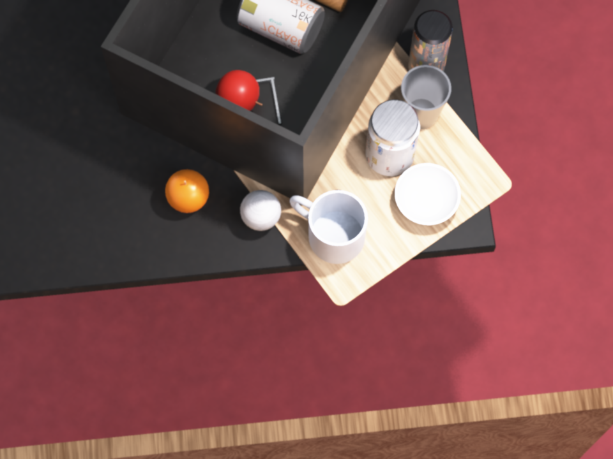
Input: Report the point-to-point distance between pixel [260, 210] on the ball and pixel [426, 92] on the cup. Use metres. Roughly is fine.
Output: 0.3
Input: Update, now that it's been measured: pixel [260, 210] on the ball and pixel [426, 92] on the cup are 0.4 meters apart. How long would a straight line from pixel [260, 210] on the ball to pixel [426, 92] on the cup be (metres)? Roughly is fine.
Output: 0.4
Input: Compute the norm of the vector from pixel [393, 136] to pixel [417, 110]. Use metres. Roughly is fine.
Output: 0.1
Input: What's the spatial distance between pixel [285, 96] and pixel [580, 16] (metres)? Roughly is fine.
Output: 1.4
